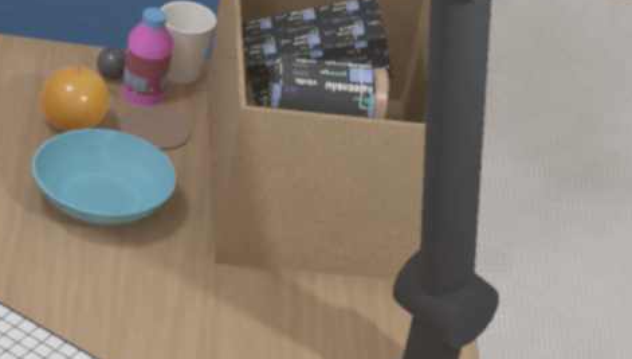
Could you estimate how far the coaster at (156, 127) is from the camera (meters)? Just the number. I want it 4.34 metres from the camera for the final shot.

3.18

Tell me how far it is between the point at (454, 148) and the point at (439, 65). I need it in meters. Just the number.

0.1

